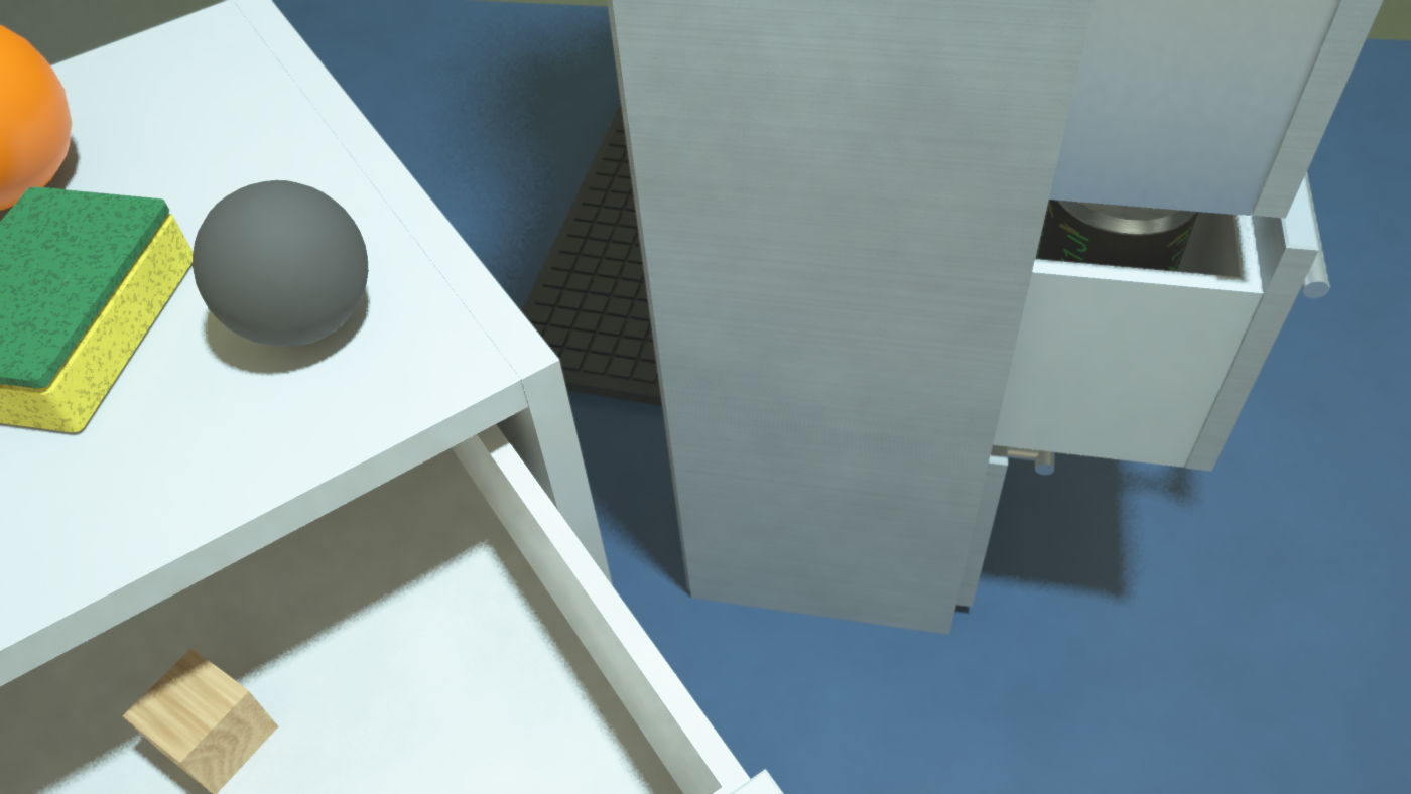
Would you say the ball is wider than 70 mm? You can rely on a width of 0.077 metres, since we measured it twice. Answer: Yep.
